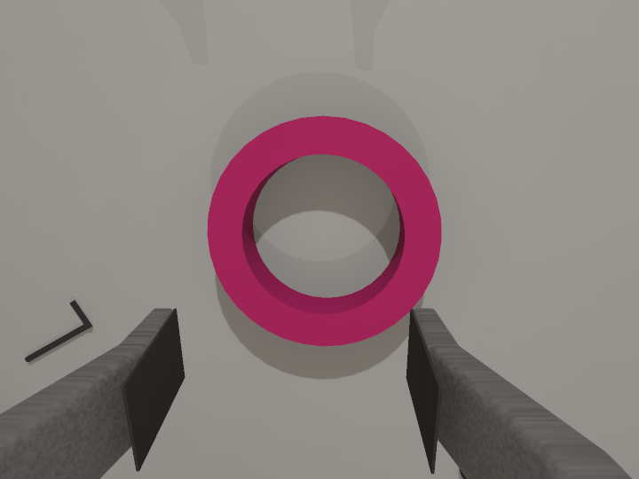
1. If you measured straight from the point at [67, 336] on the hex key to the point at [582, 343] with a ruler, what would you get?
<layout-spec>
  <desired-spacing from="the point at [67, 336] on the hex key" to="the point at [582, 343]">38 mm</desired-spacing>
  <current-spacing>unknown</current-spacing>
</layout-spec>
280 mm
